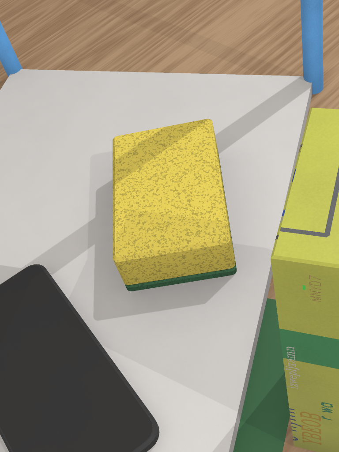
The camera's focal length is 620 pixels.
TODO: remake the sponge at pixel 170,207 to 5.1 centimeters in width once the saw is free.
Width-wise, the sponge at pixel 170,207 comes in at 6.7 centimeters.
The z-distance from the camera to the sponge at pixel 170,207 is 36.1 centimeters.
